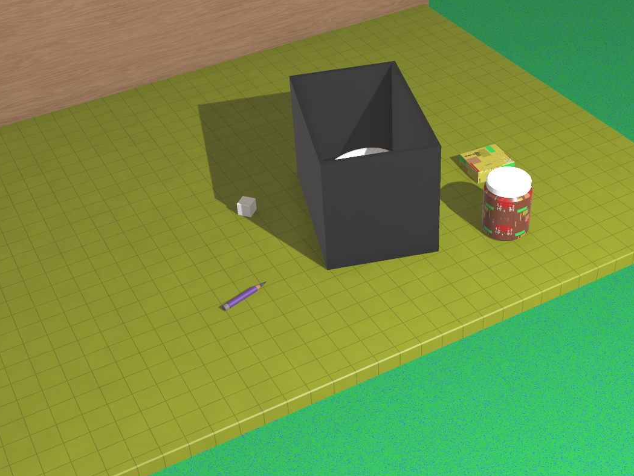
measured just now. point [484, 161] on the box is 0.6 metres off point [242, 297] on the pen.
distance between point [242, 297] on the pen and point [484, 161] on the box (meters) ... 0.6
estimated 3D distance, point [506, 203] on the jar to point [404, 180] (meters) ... 0.2
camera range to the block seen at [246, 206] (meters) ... 1.9
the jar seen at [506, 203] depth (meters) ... 1.8
